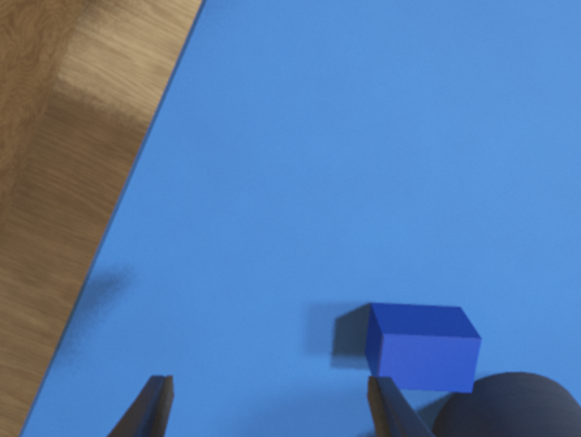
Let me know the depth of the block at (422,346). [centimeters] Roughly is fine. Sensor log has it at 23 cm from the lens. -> Depth: 23 cm.
